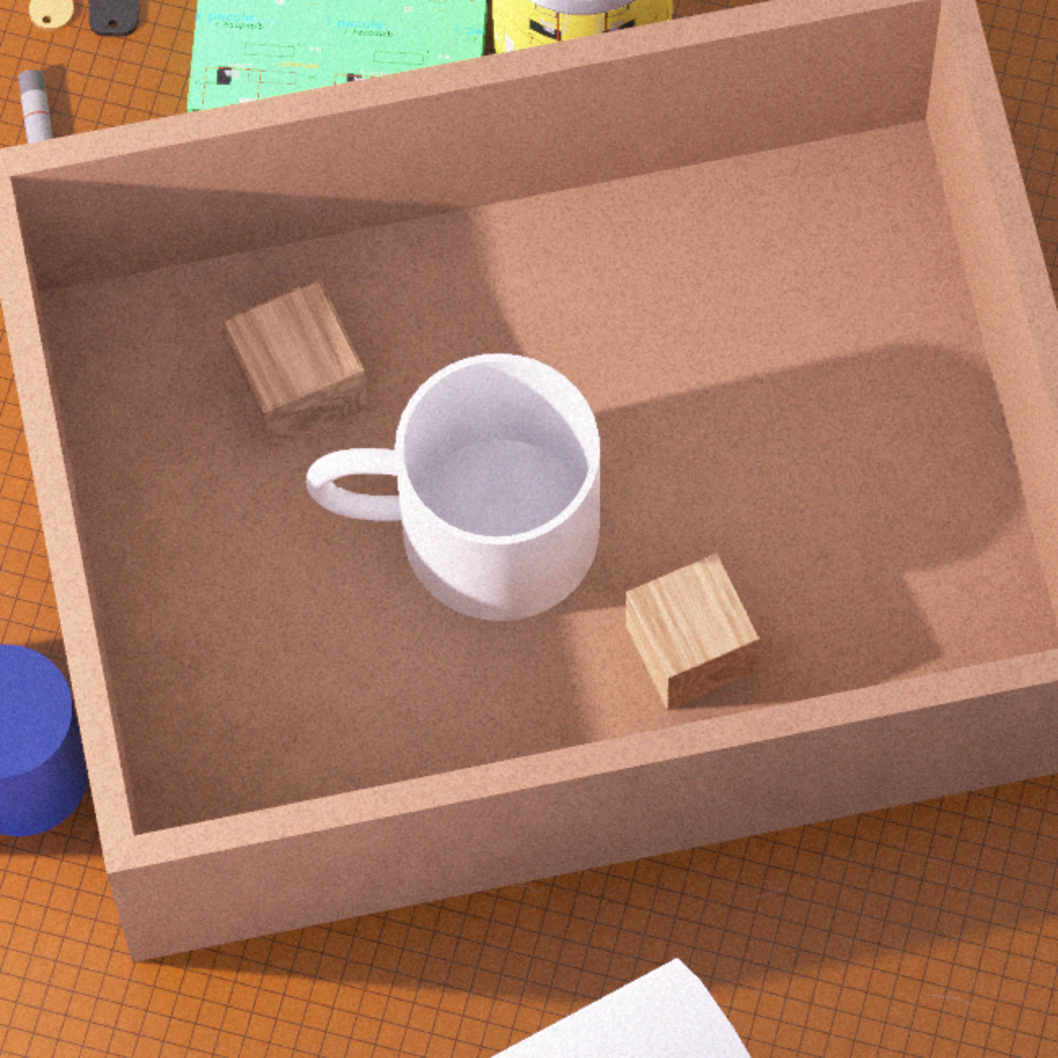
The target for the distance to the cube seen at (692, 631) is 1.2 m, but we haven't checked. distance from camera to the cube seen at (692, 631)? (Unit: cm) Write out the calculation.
Physical span ~ 4.4 cm
Edges: (640, 656), (742, 607)
Span in pixels = sqrt((742 - 640)**2 + (656 - 607)**2) = 113 px
Focal length ~ 5440 px
Depth = focal length * physical span / span in pixels = 5440 * 4.4 / 113 = 211.8 cm
